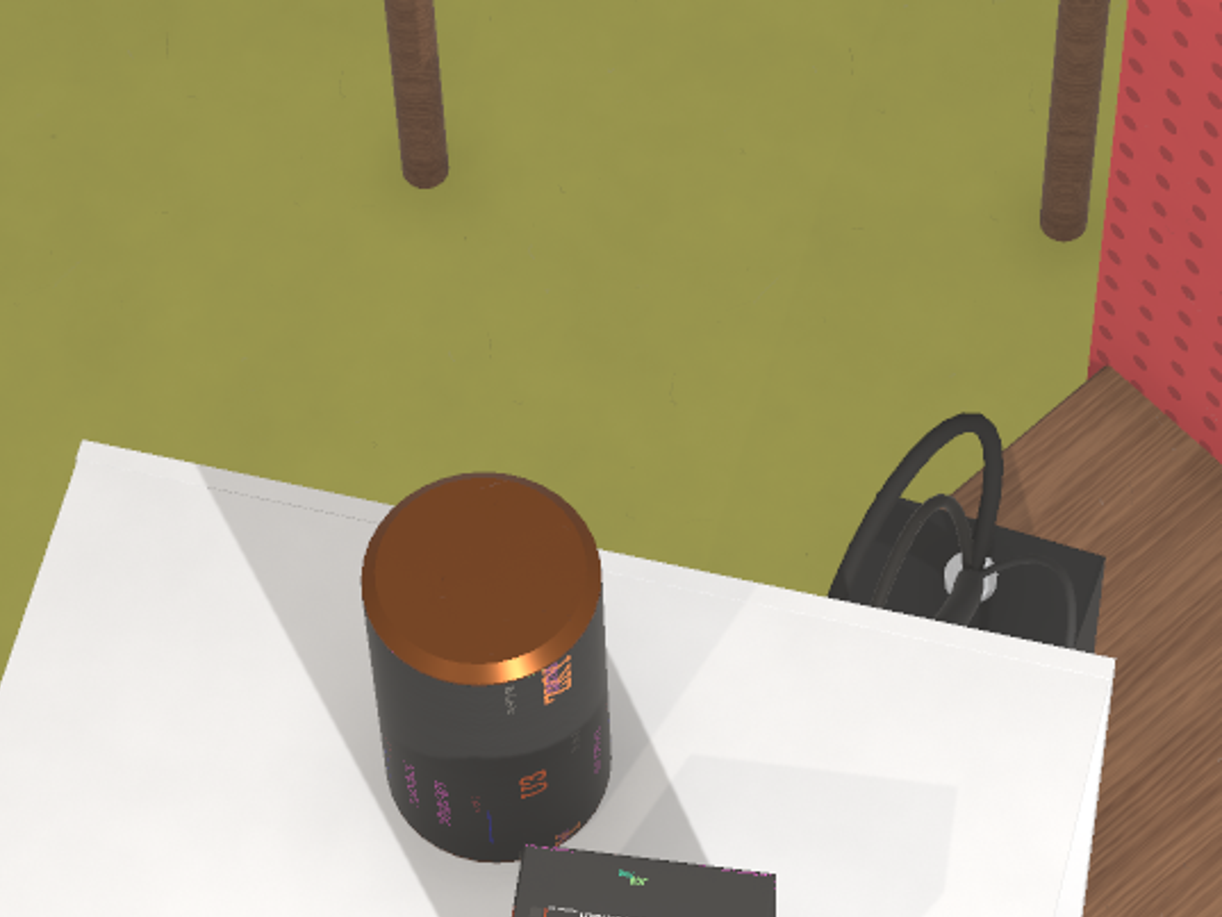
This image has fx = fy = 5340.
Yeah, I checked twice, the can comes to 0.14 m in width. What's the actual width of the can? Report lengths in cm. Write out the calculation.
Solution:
Real size ~ 14.0 cm (as stated)
So the width is 14.0 cm.
